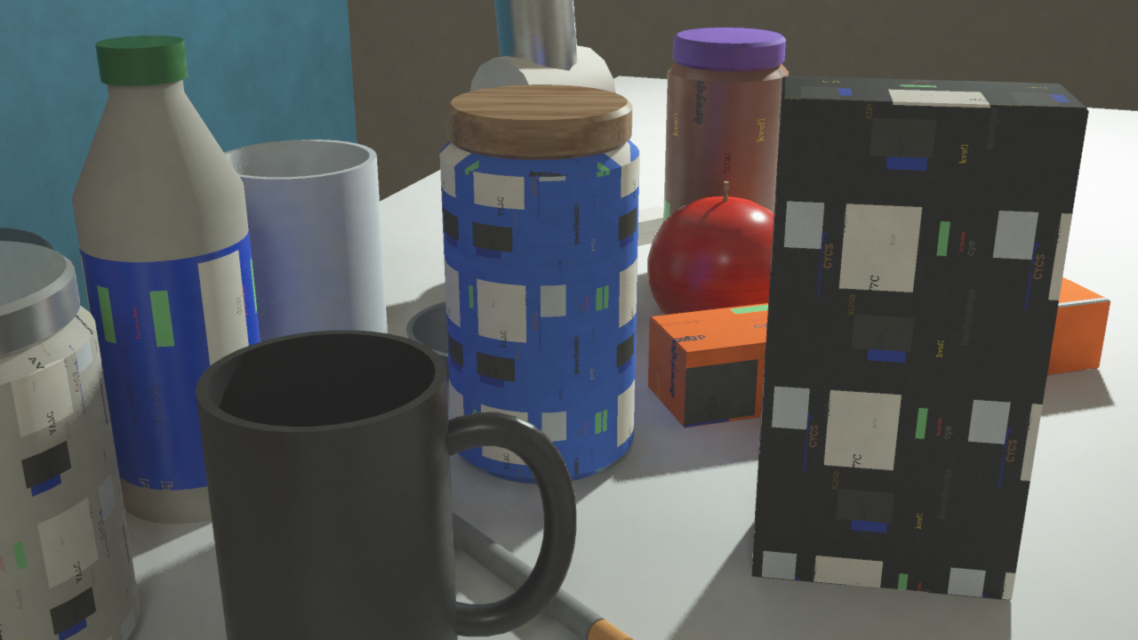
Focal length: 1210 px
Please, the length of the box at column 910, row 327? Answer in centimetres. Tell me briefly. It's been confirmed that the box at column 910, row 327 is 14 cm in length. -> 14cm.
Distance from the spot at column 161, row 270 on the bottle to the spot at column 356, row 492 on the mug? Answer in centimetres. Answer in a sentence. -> It comes to 13cm.
